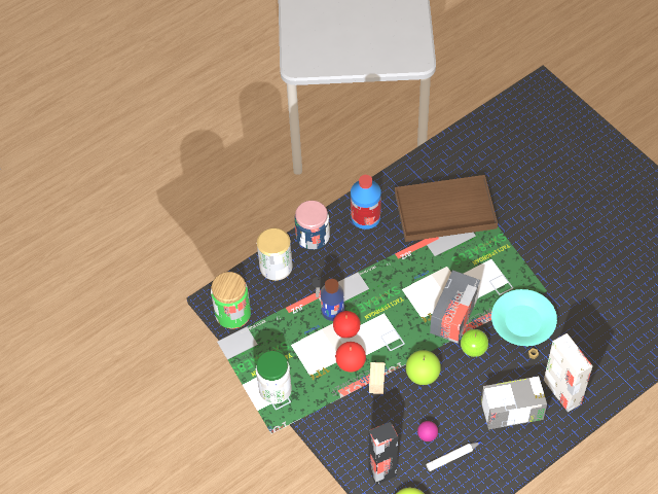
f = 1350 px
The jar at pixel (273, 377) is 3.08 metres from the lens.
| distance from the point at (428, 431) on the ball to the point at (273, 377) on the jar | 0.37 metres |
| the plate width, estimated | 0.16 metres |
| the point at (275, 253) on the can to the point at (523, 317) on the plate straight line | 0.63 metres |
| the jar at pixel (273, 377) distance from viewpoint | 3.08 metres |
